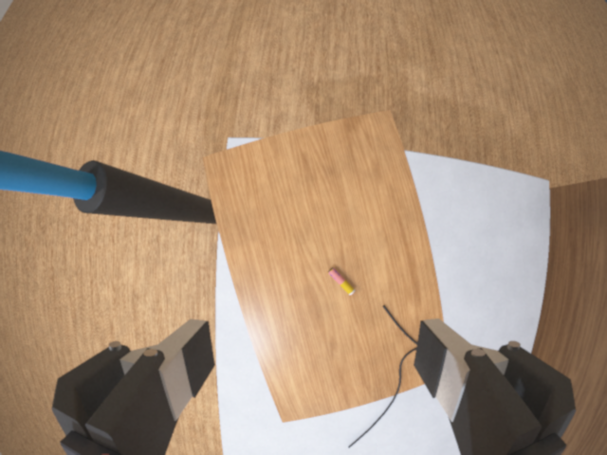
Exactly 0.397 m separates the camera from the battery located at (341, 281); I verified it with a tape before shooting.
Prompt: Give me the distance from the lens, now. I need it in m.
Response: 0.397 m

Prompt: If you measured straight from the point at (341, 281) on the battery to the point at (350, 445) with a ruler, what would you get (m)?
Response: about 0.342 m

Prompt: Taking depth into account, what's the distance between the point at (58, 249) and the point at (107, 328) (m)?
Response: about 0.618 m

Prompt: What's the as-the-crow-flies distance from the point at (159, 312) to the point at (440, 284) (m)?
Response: about 1.319 m

